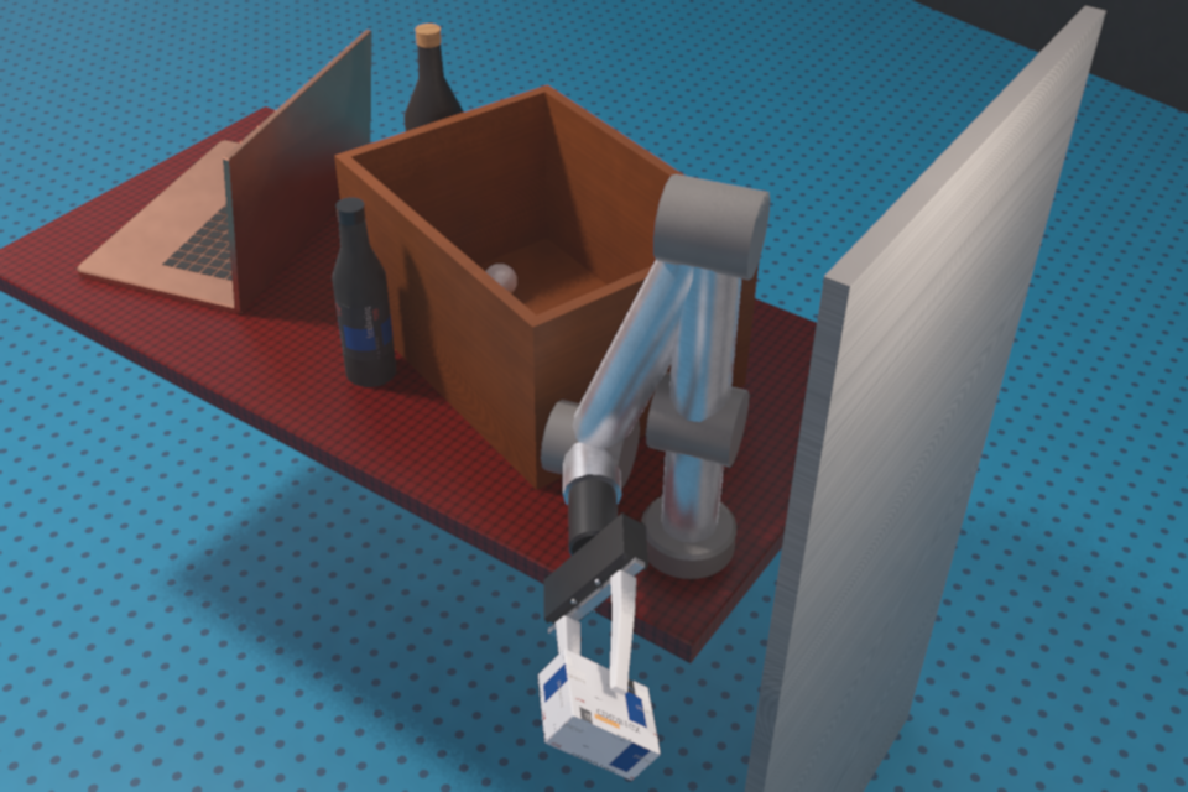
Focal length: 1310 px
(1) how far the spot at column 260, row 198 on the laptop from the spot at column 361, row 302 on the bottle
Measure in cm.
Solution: 24
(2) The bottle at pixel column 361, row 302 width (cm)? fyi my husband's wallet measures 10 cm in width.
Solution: 6
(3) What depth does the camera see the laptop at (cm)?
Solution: 158
